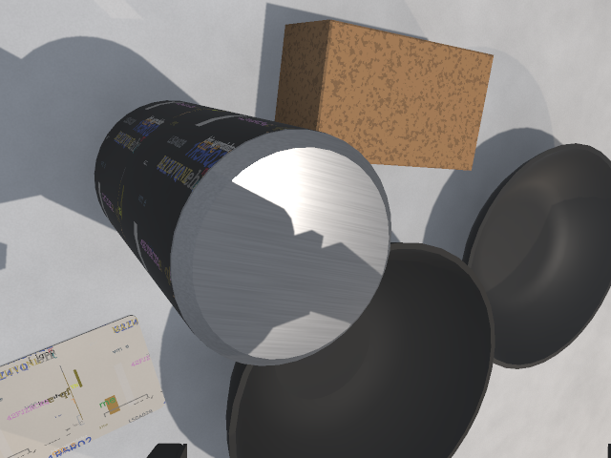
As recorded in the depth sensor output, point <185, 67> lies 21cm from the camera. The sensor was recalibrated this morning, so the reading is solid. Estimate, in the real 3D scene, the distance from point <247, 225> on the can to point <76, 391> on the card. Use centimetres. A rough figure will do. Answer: 15cm.
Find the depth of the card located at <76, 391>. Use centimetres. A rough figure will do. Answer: 22cm.
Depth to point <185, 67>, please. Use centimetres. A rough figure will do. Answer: 21cm.
